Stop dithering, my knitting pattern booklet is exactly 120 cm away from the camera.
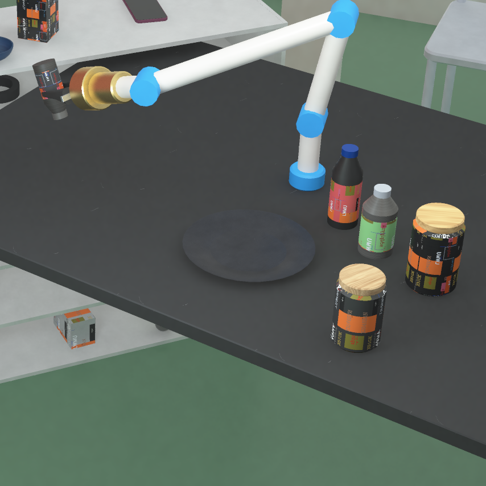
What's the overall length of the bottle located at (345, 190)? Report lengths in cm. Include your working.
Depth ≈ 261.1 cm
Edge pixels: (341, 229), (350, 144)
Size in pixels = √((350 - 341)² + (229 - 144)²) = 85 px
Focal length ≈ 1430 px
Real size = depth × size in pixels / focal length = 261.1 × 85 / 1430 = 15.5 cm
